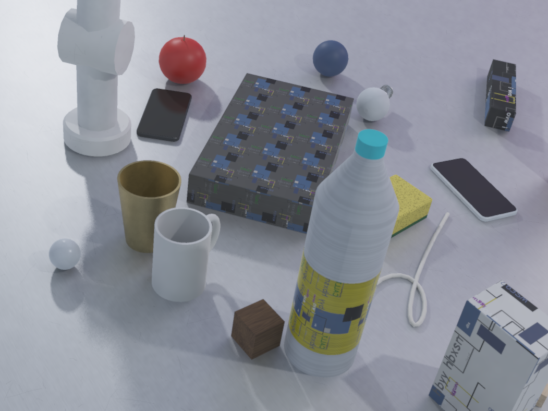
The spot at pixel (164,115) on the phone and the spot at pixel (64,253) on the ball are 0.392 metres apart.
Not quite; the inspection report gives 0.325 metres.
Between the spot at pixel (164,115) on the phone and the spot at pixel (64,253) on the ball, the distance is 0.325 metres.
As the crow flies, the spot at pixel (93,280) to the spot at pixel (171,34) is 0.574 metres.
